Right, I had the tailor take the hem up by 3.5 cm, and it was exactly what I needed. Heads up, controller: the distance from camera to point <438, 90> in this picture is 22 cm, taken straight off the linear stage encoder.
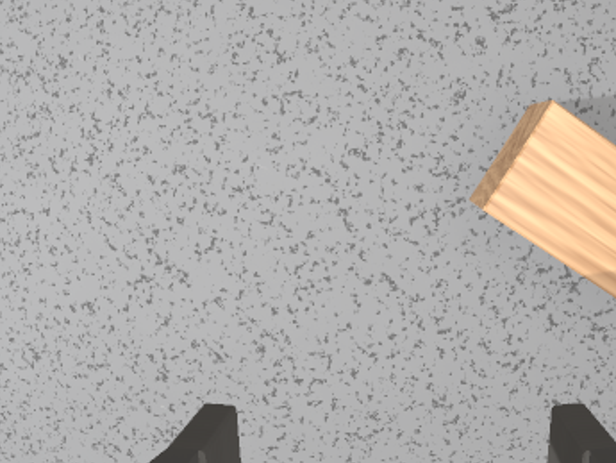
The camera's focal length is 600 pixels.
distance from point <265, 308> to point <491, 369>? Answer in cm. 9.6
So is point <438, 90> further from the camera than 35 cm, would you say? No.
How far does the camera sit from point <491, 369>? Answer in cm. 23.5
